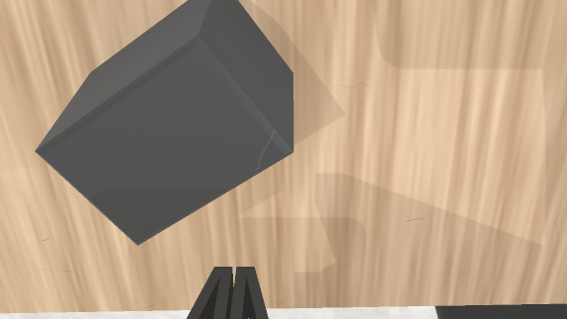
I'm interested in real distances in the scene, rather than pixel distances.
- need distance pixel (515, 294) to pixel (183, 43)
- About 14.8 cm.
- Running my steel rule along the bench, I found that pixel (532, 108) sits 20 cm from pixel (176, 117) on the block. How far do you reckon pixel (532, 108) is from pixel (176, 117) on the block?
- 20 cm.
